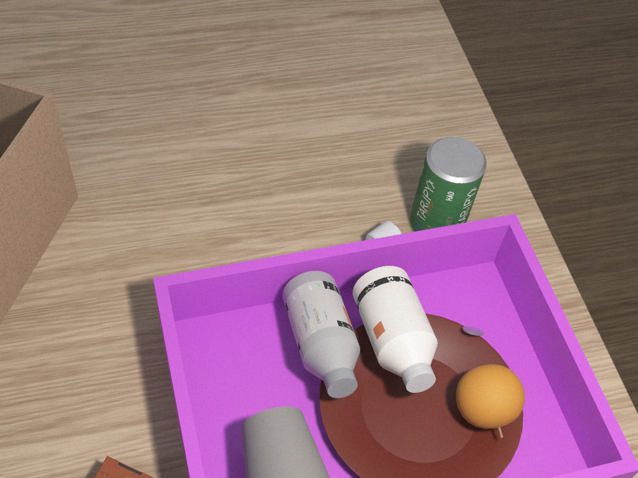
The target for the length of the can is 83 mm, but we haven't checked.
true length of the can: 105 mm
